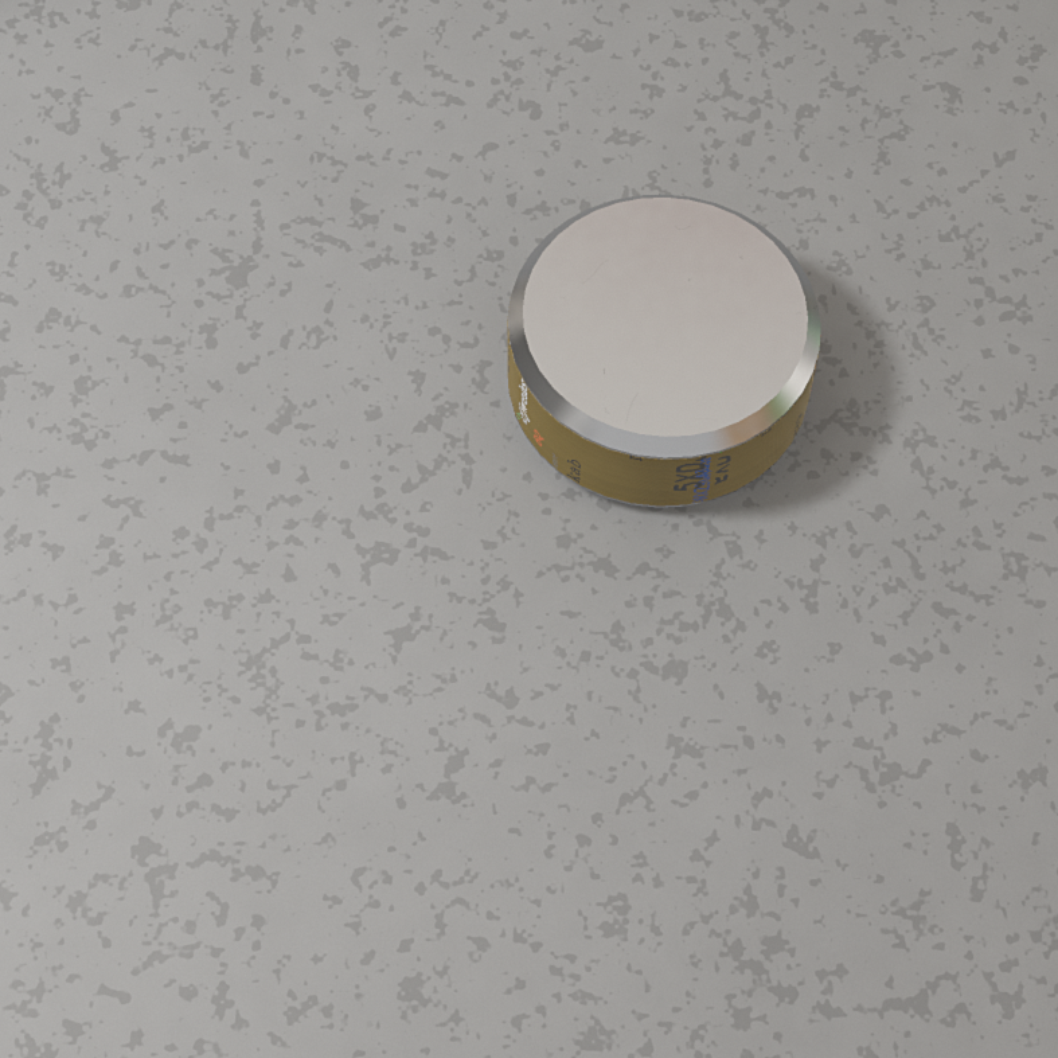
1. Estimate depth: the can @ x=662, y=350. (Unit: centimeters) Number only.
63.8
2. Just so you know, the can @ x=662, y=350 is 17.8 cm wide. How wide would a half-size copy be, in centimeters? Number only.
8.9
